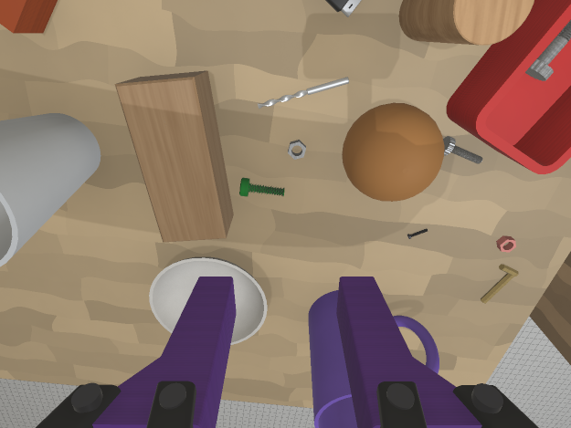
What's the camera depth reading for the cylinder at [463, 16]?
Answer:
Approx. 14.9 cm.
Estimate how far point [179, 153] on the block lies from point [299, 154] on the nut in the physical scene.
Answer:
Approx. 9.1 cm.
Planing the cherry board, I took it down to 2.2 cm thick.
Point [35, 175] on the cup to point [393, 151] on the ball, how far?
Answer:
Approx. 20.8 cm.
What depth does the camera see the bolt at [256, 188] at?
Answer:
Approx. 27.3 cm.
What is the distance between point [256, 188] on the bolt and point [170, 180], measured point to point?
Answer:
Approx. 6.8 cm.
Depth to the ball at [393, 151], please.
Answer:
Approx. 20.1 cm.
